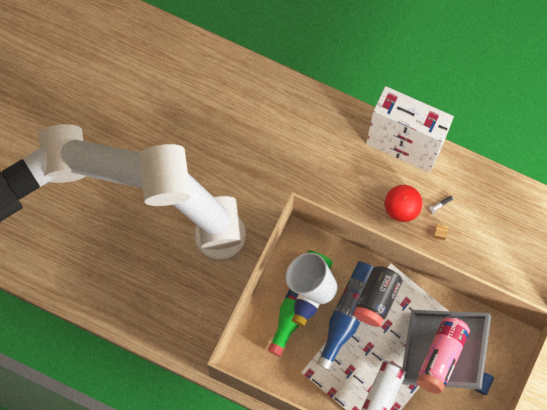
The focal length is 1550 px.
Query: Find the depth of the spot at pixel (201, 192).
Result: 2.97 meters.
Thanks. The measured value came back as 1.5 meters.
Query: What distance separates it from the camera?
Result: 1.5 meters.
